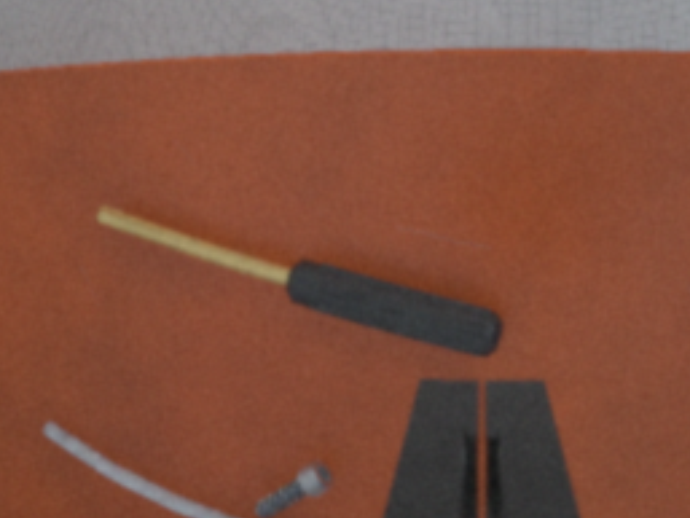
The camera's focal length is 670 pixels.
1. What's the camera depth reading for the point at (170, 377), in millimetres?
261
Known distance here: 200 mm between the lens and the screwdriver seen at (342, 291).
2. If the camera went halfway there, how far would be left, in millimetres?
100
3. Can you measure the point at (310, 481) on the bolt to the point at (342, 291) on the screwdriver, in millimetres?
71
